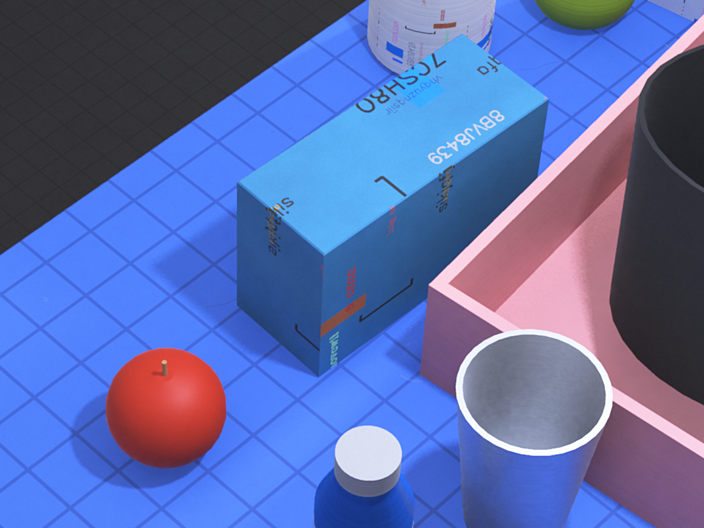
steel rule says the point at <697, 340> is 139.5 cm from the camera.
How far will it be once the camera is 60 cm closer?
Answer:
That comes to 79.5 cm.
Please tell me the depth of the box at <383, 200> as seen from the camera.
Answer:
The camera is 144.8 cm from the box at <383, 200>.
